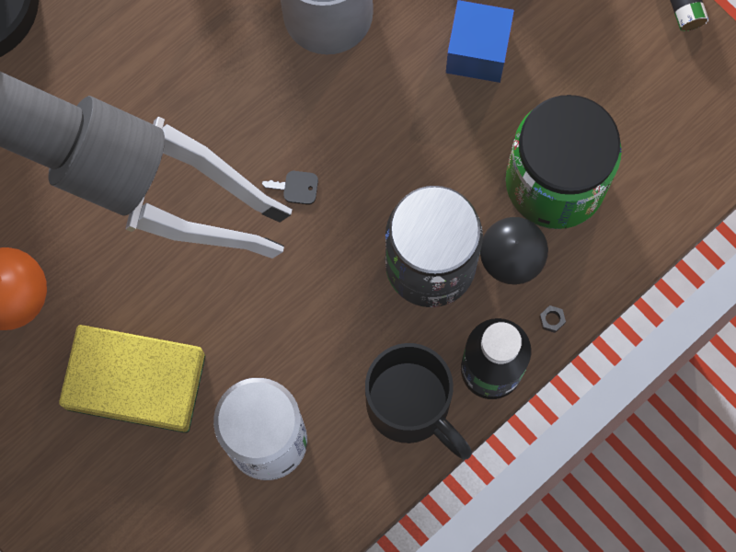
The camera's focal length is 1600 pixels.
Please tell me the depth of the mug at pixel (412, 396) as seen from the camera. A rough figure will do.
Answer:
About 1.3 metres
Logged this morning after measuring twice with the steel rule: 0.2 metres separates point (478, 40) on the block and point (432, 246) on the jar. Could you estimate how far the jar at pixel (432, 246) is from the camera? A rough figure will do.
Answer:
About 1.2 metres
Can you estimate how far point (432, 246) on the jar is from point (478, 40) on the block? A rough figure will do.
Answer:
0.2 metres
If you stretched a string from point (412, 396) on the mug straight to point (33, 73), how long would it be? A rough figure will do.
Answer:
About 0.4 metres
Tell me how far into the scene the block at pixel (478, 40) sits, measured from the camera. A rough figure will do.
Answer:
About 1.3 metres
